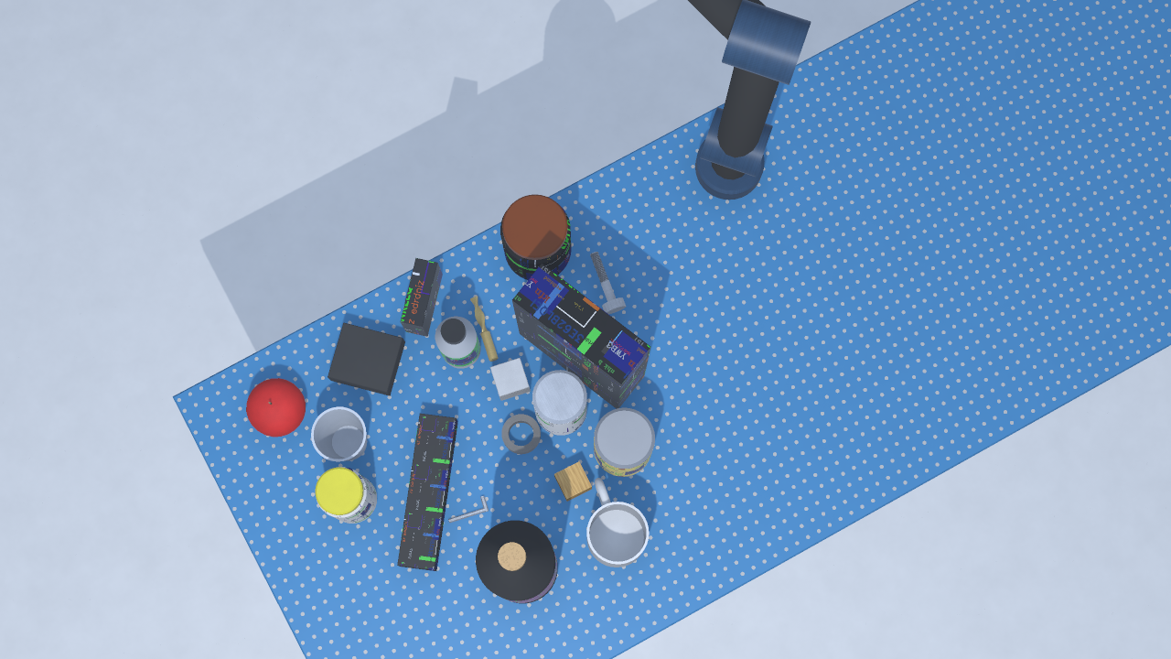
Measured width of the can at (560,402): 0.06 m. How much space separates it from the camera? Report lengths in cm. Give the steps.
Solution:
True size = 6.0 cm (your figure)
Edges: (533, 402), (586, 402)
Size in pixels = 586 - 533 = 53 px
Focal length: about 1660 px
Distance from the camera = focal length * true size / size in pixels = 1660 * 6.0 / 53 = 187.9 cm
